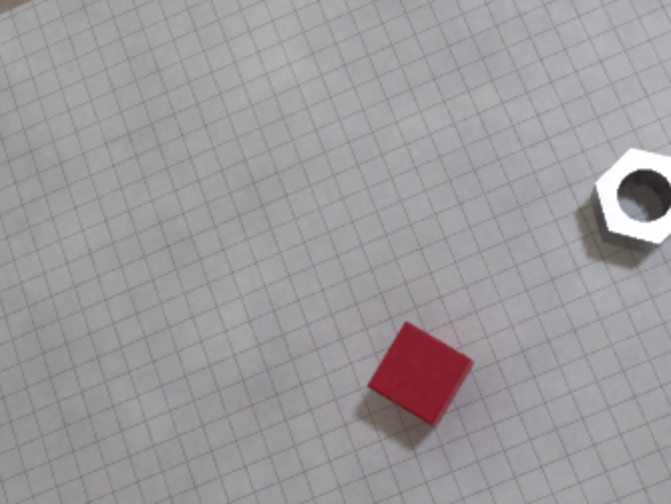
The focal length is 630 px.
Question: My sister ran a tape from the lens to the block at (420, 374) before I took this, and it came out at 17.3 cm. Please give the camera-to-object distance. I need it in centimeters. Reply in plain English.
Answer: Depth: 17.3 centimetres.

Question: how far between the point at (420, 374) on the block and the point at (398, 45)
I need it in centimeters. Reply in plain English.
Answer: I get 11.5 centimetres.

